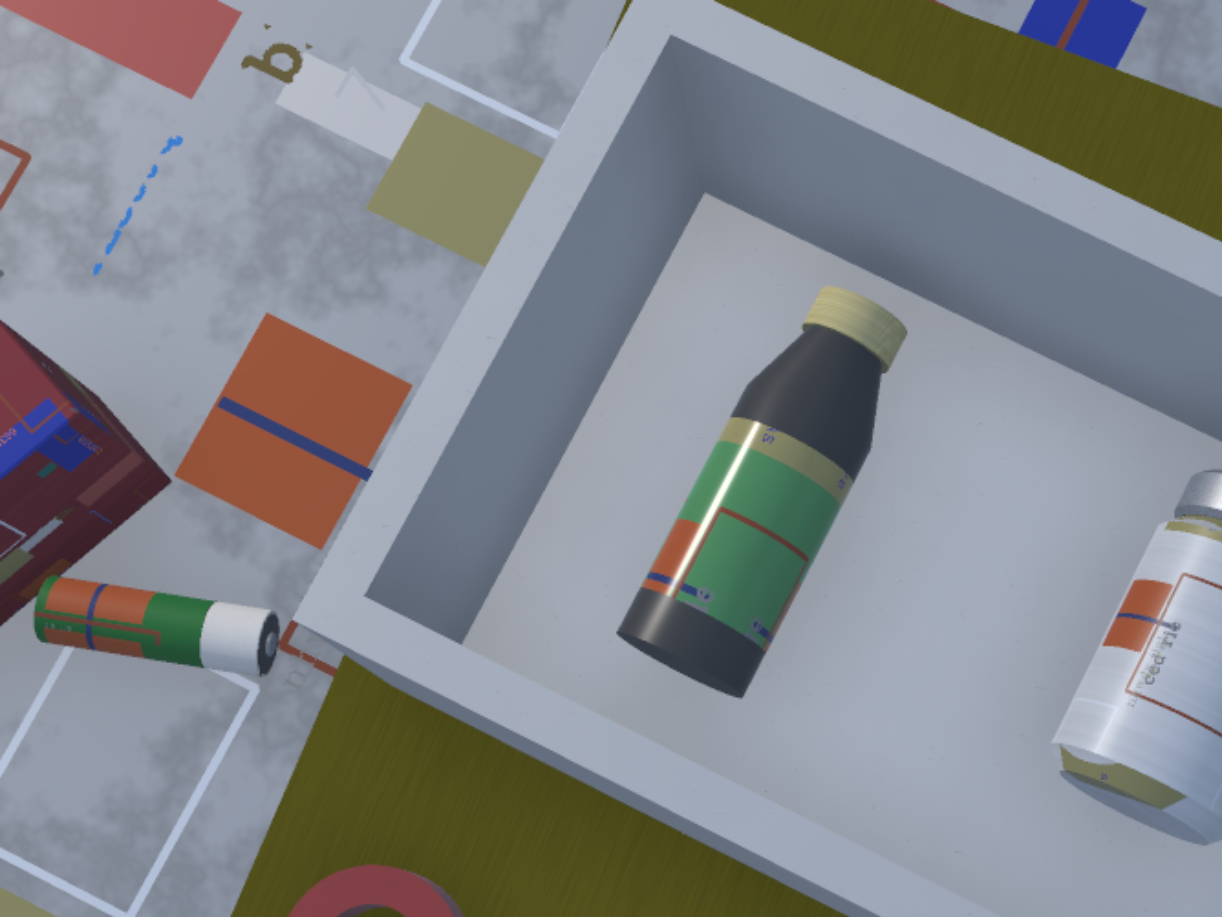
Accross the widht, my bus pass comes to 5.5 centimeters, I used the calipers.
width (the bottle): 4.2 centimeters.
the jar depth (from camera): 62.6 centimeters.
